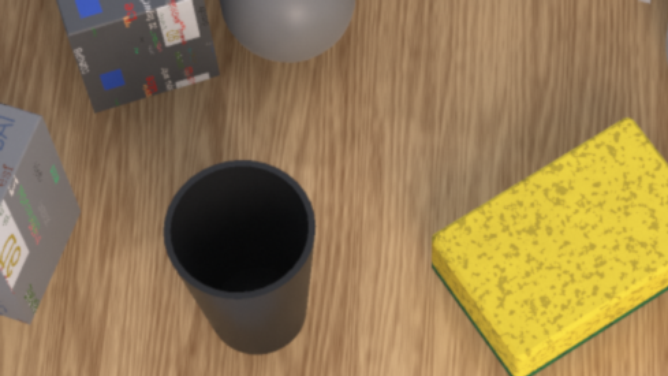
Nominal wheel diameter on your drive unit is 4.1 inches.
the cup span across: 2.5 inches
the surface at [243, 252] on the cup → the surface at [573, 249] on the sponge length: 6.1 inches
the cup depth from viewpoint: 36.5 inches
